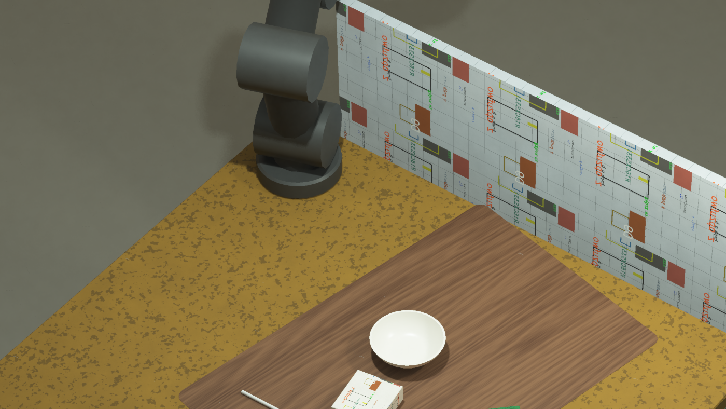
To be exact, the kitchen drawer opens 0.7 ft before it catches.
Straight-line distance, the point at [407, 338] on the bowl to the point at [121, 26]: 6.5 ft.
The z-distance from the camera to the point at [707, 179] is 15.6 ft.
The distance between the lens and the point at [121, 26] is 21.3 ft.
